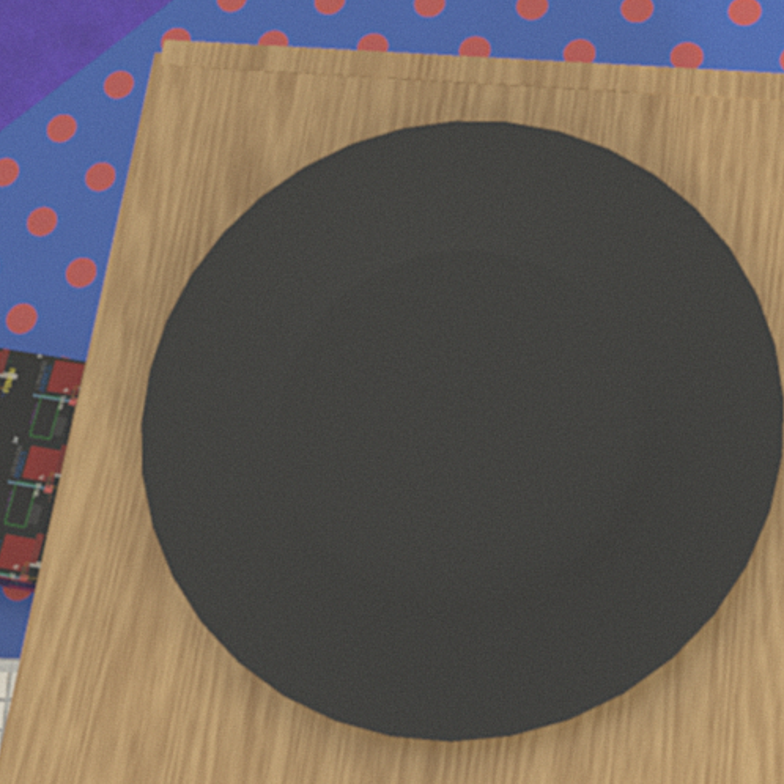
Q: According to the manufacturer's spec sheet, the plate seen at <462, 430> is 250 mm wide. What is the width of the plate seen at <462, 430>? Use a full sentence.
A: For the plate seen at <462, 430>, the width is 250 mm.
